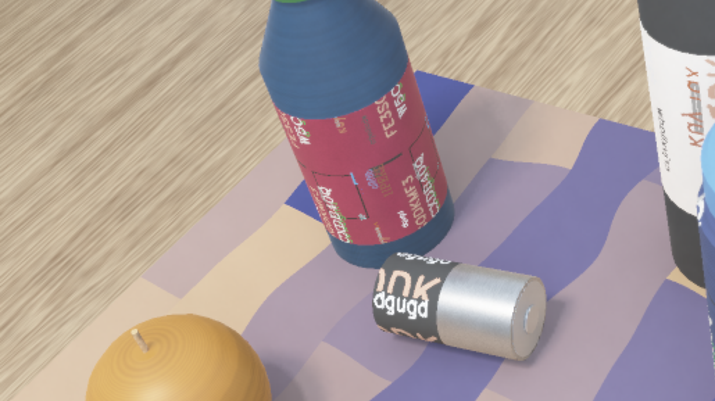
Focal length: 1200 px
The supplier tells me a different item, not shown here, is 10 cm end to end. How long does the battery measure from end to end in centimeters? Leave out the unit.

6.7

